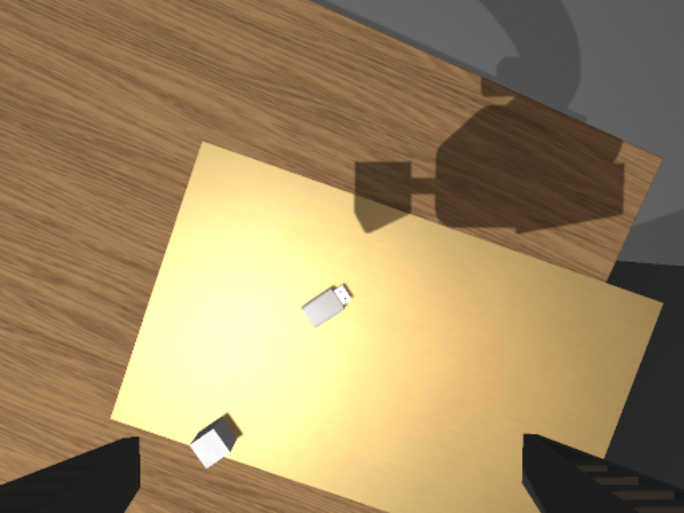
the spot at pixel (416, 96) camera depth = 344 mm
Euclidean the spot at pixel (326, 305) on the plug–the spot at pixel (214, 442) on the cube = 139 mm
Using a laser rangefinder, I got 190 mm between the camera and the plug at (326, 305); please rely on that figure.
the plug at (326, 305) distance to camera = 190 mm
